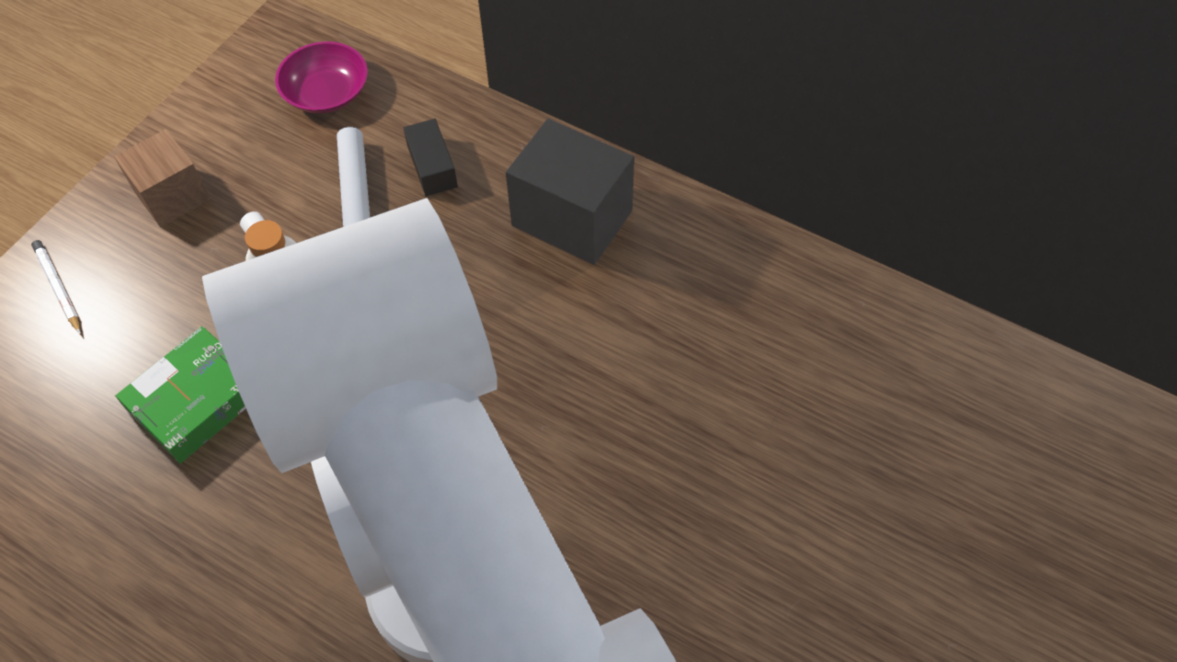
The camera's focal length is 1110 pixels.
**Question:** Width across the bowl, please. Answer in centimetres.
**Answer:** 9 cm

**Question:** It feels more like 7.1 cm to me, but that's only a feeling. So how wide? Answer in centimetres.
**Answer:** 9 cm

